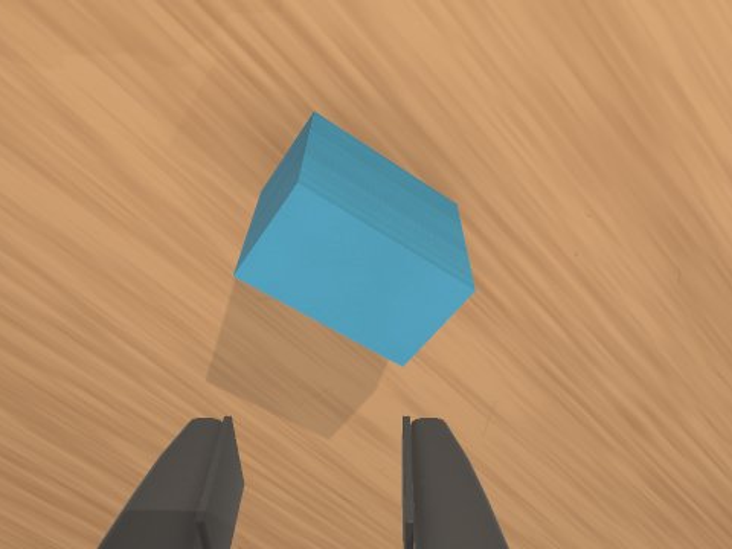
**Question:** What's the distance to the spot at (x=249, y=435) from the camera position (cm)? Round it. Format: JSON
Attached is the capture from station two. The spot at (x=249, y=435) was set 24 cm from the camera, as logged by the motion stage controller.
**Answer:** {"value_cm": 24}

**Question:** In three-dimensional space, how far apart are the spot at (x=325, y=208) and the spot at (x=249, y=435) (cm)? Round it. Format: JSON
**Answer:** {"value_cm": 13}

